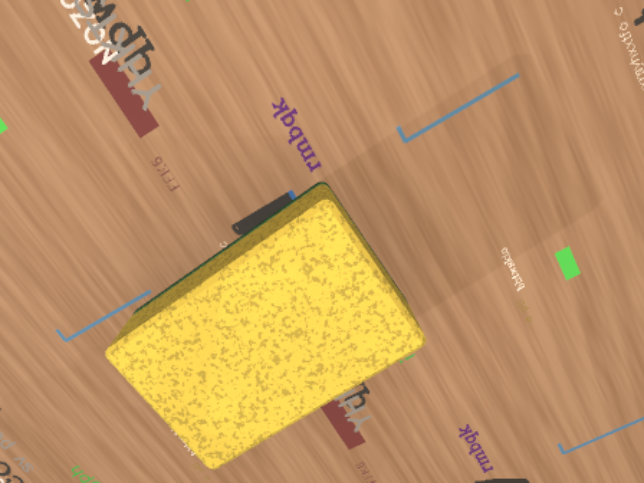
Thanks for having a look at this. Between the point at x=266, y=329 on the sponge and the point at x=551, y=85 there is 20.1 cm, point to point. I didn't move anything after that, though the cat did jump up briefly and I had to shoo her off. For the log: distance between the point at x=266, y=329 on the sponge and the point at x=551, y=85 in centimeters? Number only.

20.1

